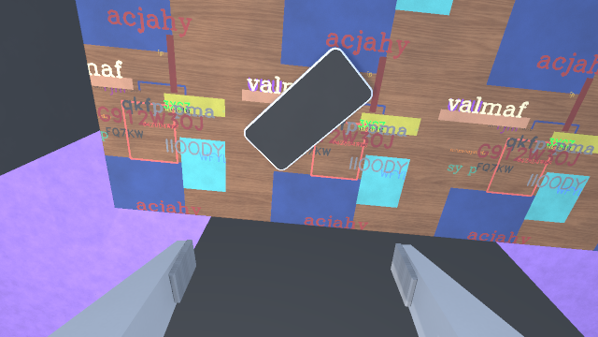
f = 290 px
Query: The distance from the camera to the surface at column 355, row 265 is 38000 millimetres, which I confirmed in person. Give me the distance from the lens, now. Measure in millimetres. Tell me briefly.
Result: About 865 millimetres, going by the photo. Is 38000 millimetres a typo?
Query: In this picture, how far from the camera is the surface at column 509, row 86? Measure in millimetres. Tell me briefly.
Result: It's roughly 351 millimetres from the lens.
